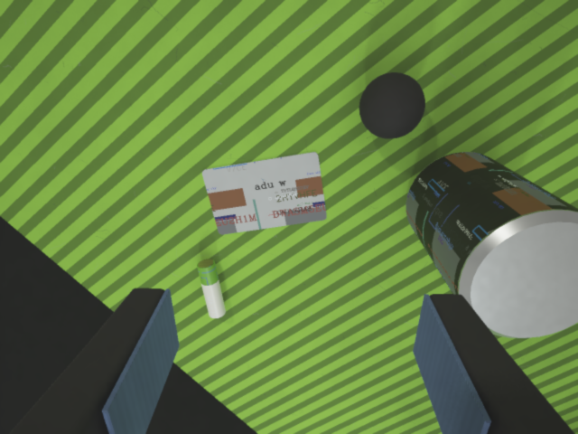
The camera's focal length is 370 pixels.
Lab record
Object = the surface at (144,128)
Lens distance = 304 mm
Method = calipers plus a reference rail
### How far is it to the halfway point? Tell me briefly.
Going by the figure you gave, it's 152 mm.

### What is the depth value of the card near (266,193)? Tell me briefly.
That's 324 mm.

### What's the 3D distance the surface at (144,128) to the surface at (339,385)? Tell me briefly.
333 mm

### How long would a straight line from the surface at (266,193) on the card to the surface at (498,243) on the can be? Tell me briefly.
Straight line: 185 mm.

